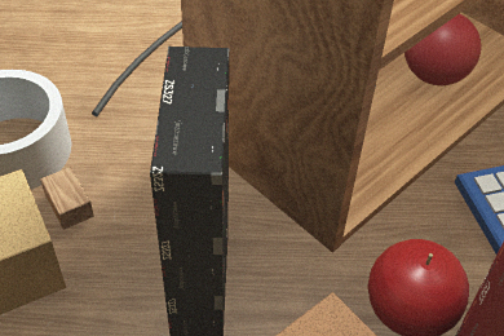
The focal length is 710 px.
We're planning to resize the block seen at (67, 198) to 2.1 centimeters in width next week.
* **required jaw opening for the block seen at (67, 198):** 2.6 centimeters
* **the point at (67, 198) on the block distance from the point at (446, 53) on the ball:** 33.2 centimeters
